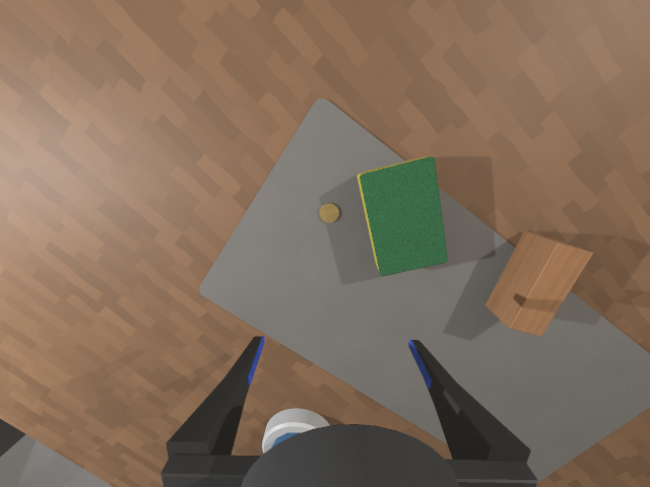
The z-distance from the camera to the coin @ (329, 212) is 25.7 centimeters.
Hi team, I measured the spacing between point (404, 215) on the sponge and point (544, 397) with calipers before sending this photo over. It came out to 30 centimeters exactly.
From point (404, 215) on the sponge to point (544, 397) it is 30 centimeters.
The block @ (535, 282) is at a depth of 22.7 centimeters.
